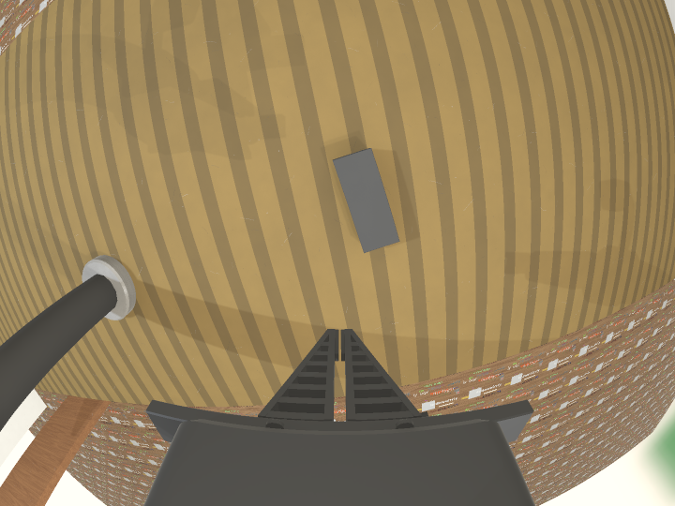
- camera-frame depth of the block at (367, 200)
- Estimated at 10.4 in.
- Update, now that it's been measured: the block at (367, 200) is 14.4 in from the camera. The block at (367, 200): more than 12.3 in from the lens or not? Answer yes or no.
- yes
